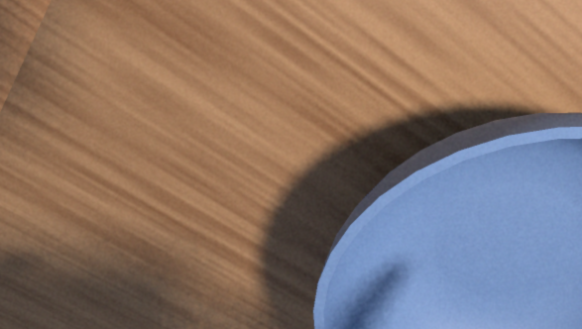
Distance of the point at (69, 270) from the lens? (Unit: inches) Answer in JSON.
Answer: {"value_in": 8.8}
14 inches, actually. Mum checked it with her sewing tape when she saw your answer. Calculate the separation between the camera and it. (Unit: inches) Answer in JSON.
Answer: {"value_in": 14}
